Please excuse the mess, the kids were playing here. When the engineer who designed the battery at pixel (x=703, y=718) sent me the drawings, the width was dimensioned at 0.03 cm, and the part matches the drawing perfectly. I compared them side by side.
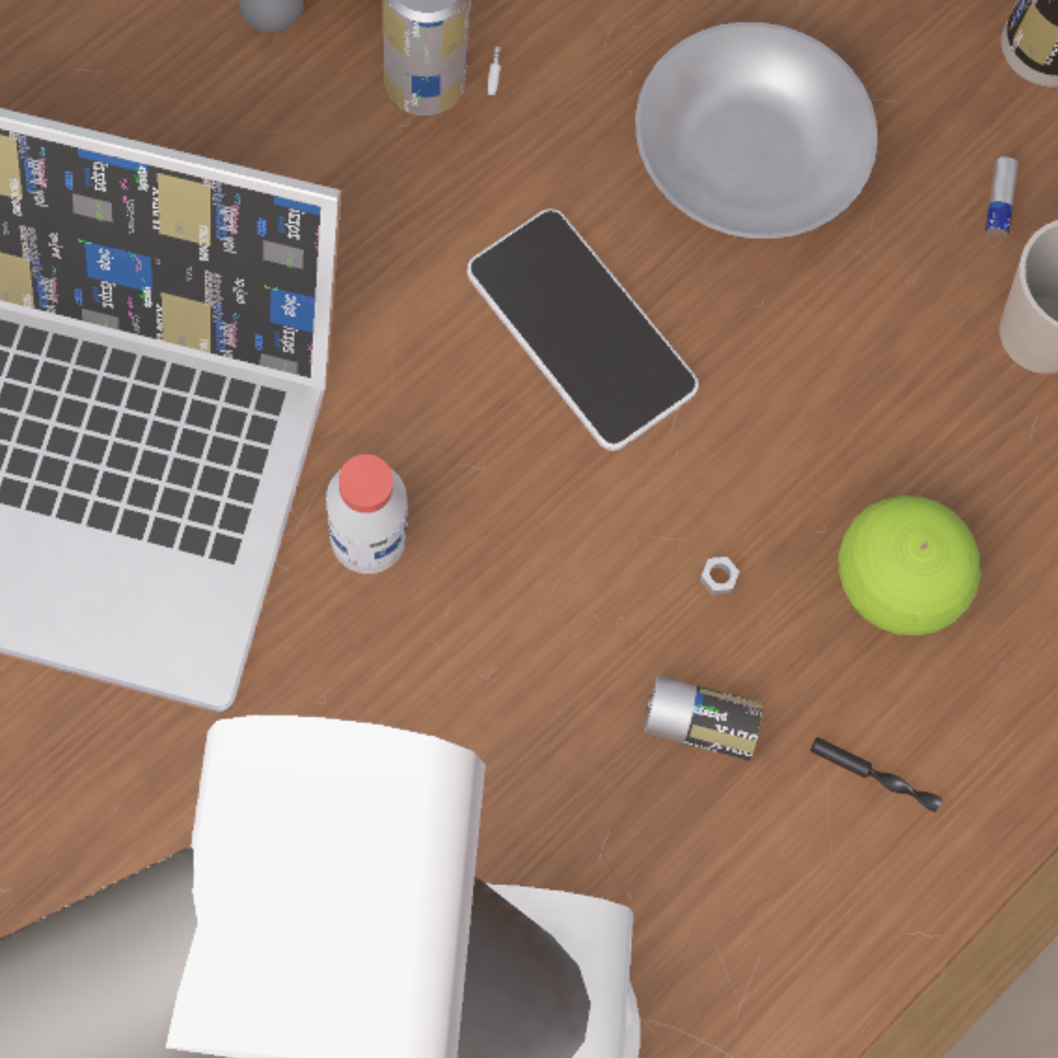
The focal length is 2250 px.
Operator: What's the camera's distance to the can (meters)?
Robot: 1.34m
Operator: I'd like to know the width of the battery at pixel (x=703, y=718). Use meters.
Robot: About 0.03m, going by the photo. Is 0.03 cm a typo?
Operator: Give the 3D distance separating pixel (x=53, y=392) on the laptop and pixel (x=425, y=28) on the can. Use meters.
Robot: 0.32m
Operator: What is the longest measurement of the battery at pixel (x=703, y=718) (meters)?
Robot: 0.06m
